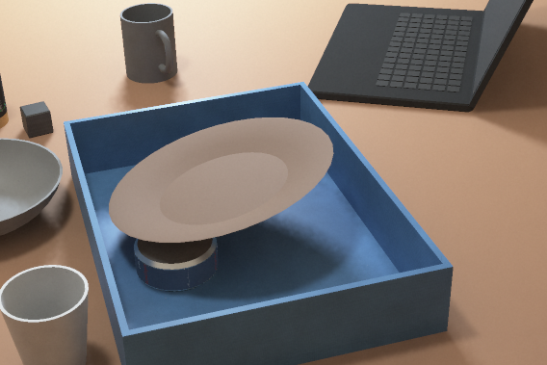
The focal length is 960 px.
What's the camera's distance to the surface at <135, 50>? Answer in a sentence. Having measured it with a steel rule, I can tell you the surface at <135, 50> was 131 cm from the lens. The surface at <135, 50> is at a depth of 131 cm.
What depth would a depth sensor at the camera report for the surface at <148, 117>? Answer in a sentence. The distance from the camera to the surface at <148, 117> is 111.1 cm.
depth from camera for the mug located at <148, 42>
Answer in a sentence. The z-distance from the camera to the mug located at <148, 42> is 130.1 cm.
